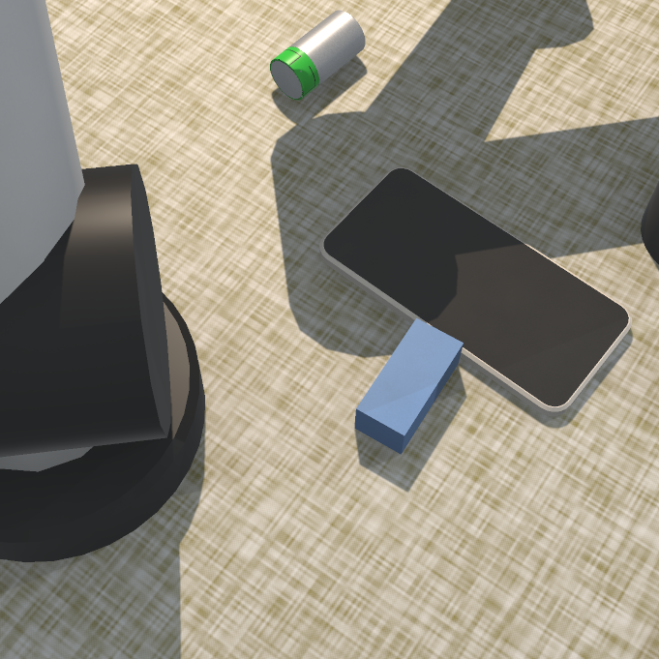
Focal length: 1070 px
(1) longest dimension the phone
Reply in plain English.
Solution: Roughly 147 millimeters at its longest.
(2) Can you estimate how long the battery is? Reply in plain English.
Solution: Around 56 millimeters long.
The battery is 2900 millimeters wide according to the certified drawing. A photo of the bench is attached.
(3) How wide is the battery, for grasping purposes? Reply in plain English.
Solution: It looks closer to 25 millimeters, so I'd double-check that 2900 millimeters.
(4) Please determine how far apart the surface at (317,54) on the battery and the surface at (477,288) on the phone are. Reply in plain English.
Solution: That's roughly 159 millimeters.
